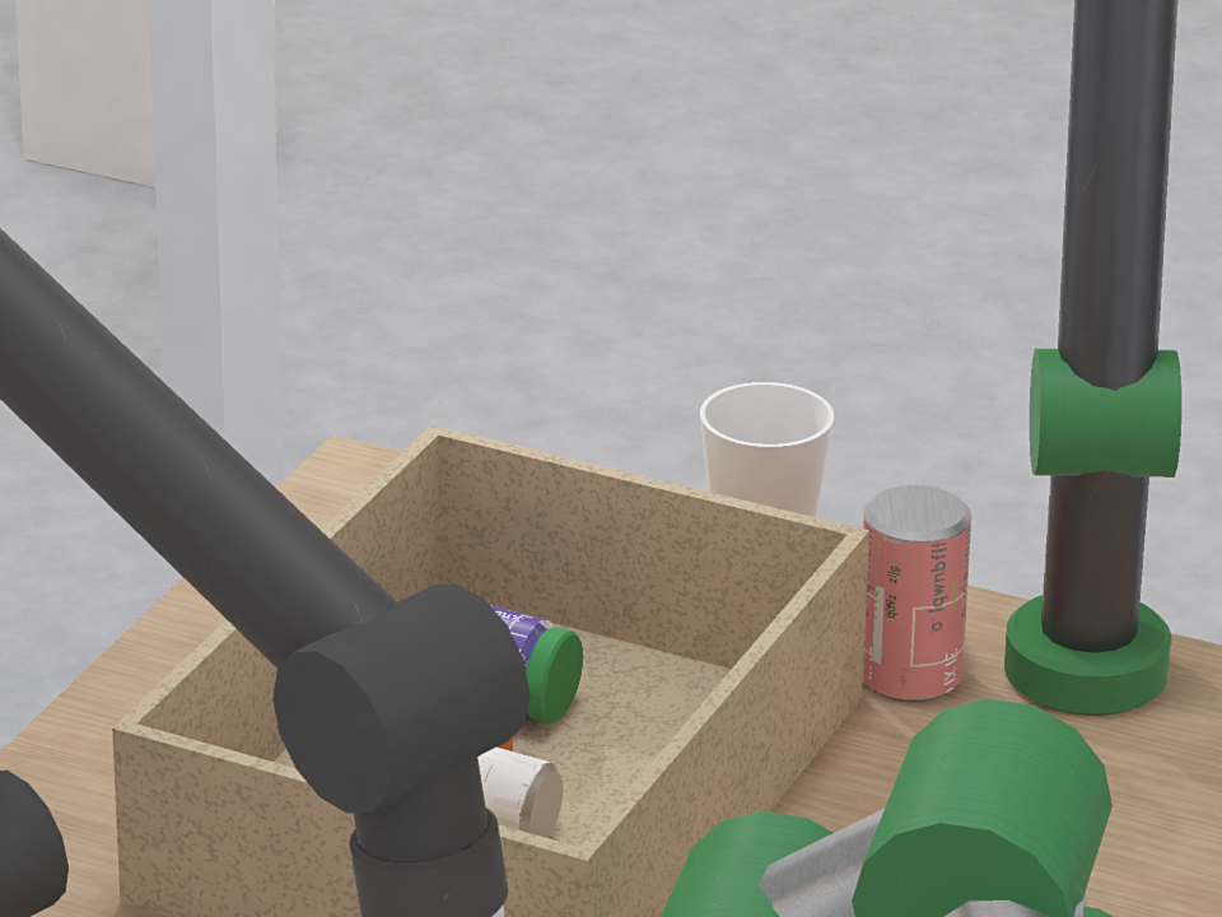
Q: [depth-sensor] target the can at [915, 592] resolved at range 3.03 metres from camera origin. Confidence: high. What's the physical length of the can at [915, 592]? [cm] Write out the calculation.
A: Depth = 303.0 cm (as stated)
Edge pixels: (917, 485), (917, 701)
Apparent size = 701 − 485 = 216 px
Focal length ≈ 4800 px
True size = depth × apparent size / focal length = 303.0 × 216 / 4800 = 13.6 cm
